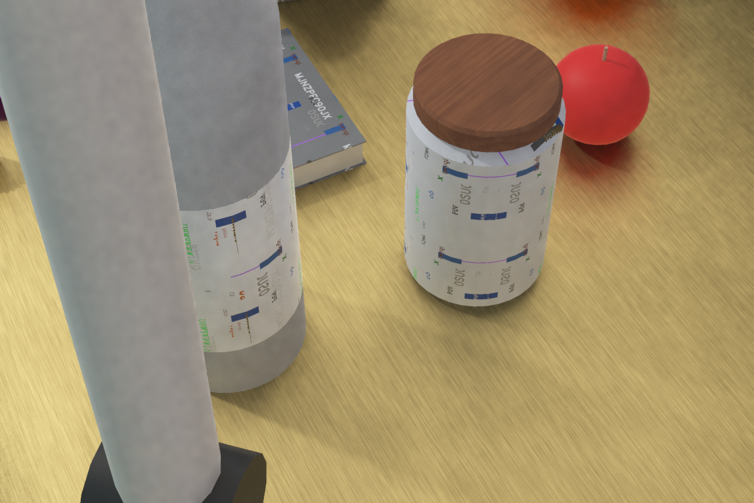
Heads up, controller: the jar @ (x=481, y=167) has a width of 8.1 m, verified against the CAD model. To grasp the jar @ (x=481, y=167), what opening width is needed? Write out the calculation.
8.1 m can't be right, so I'll go by the picture.
Distance from the camera ≈ 67.8 cm
Endpoints: (405, 166), (557, 172)
Size in the image = √((557 - 405)² + (172 - 166)²) = 152 px
Focal length ≈ 1260 px
Real size = distance from the camera × size in the image / focal length = 67.8 × 152 / 1260 = 8.2 cm
